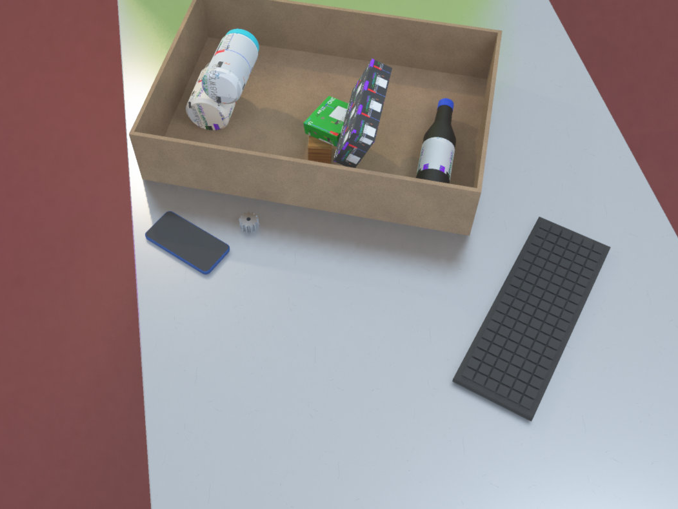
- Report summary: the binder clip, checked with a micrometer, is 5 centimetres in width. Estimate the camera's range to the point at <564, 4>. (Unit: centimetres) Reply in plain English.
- About 297 centimetres from the camera.
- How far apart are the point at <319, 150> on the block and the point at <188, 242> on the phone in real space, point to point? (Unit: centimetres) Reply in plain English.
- That's roughly 29.1 centimetres.
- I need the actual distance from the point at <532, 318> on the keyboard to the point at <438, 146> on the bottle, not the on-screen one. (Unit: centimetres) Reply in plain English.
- They're about 35.2 centimetres apart.
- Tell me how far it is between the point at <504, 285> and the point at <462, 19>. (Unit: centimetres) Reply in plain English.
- I'd say 68.3 centimetres.
